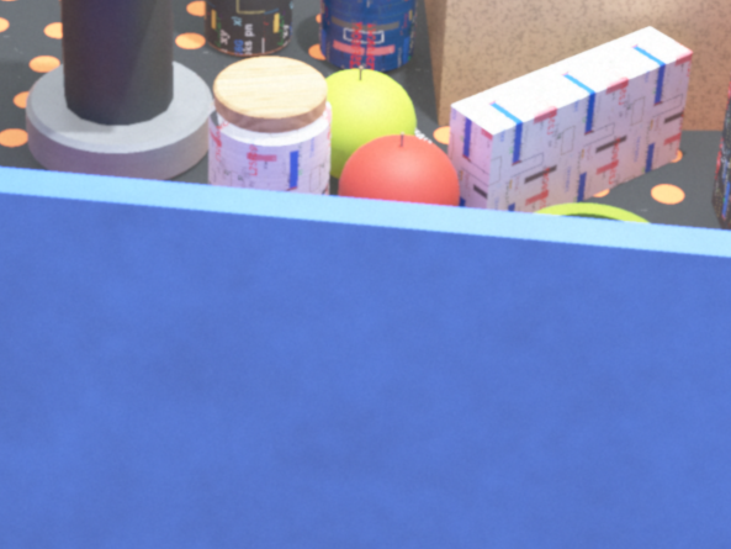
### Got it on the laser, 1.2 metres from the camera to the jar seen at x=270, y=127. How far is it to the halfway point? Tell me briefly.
It works out to 0.6 metres.

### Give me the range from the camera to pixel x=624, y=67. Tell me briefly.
Depth: 1.288 metres.

